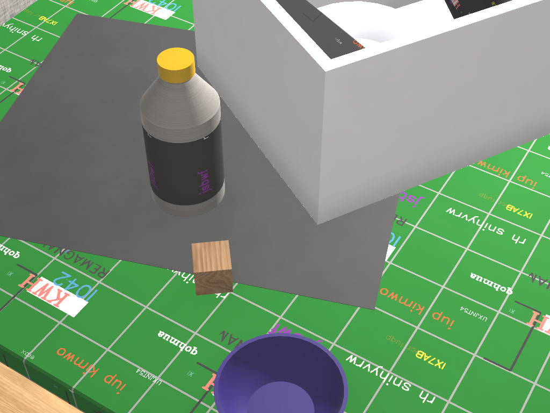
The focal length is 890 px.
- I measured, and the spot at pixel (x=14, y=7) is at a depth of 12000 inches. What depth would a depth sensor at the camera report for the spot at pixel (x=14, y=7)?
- That 12000 inches doesn't fit this picture. I'd estimate 48.8 inches.
